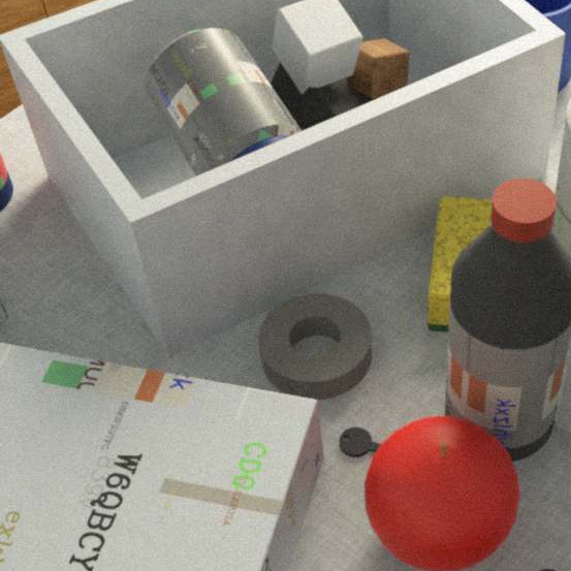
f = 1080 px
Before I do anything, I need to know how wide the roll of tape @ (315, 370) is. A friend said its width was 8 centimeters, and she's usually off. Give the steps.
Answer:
Distance ≈ 66.0 cm
Edges: (260, 356), (371, 337)
Apparent span = √((371 − 260)² + (356 − 337)²) = 113 px
True span = distance × apparent span ÷ focal length = 66.0 × 113 ÷ 1080 = 6.9 cm
